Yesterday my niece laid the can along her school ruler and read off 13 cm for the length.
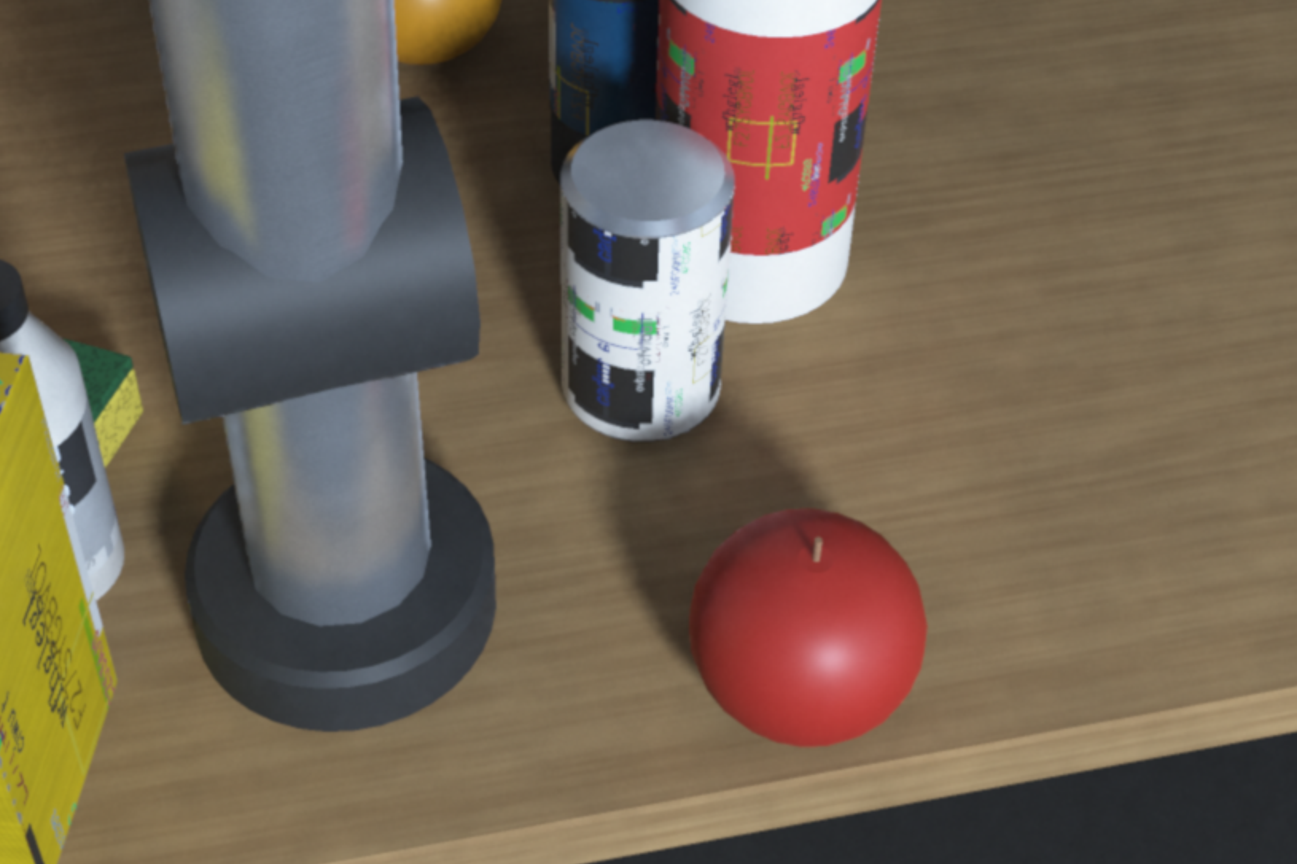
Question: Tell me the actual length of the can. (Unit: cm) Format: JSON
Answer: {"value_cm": 13}

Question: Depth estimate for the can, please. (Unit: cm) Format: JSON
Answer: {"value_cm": 75.2}

